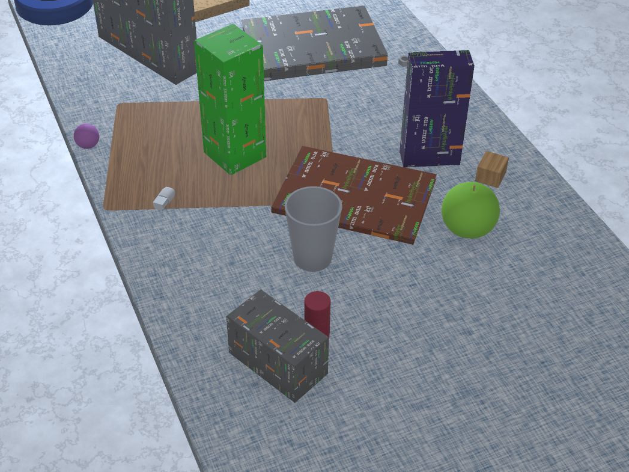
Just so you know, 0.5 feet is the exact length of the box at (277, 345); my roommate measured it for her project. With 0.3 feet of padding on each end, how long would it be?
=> 1.1 feet
